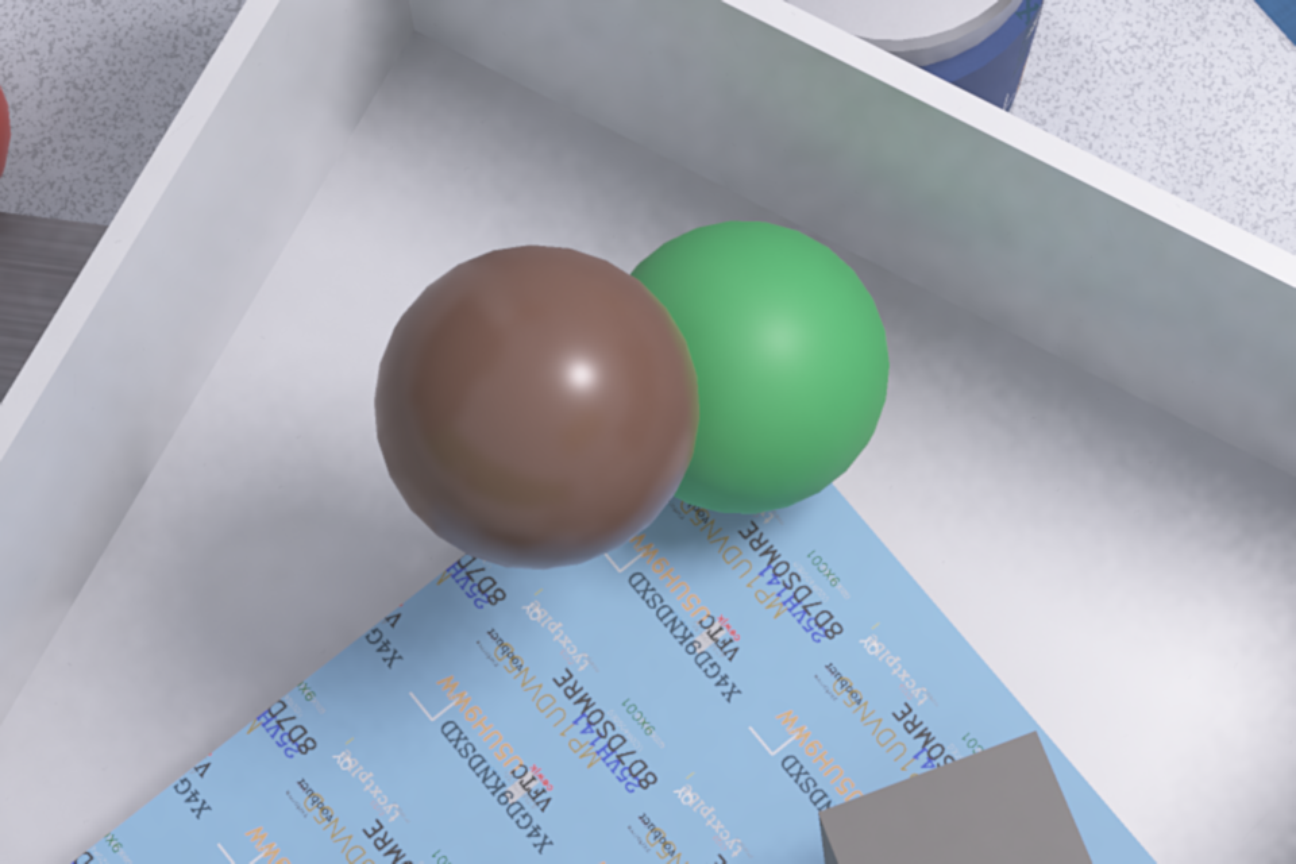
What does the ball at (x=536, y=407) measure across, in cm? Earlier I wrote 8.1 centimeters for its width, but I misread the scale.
About 6.8 centimeters
